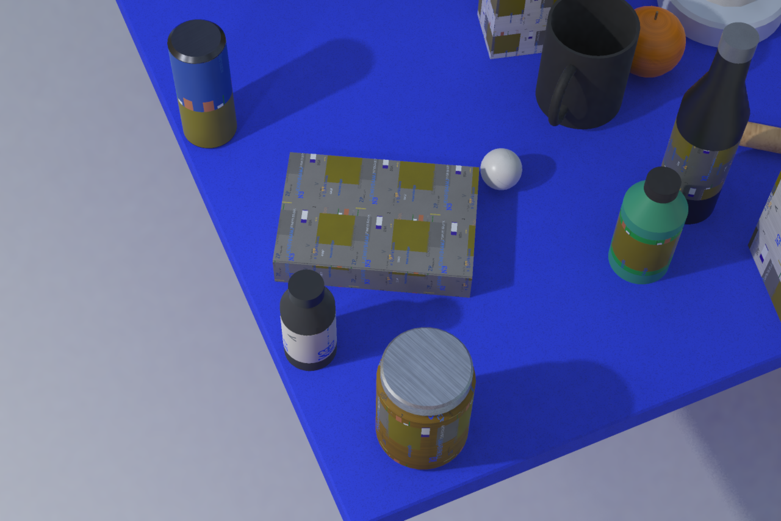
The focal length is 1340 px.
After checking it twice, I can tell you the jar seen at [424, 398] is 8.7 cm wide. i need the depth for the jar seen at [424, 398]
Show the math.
Real size ~ 8.7 cm, as given
Edges: (375, 396), (472, 400)
Apparent size = sqrt((472 - 375)**2 + (400 - 396)**2) = 97 px
Depth = focal length * real size / apparent size = 1340 * 8.7 / 97 = 120.2 cm
